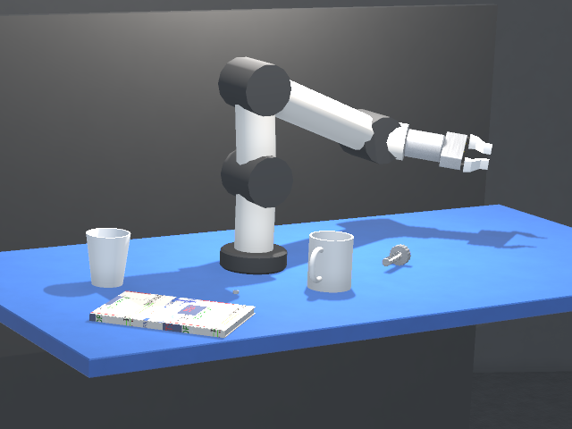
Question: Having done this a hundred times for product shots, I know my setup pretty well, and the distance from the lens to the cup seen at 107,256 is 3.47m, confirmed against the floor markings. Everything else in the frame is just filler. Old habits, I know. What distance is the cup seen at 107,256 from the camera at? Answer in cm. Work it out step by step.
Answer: Distance = 347.0 cm, as given
Answer: 347.0 cm
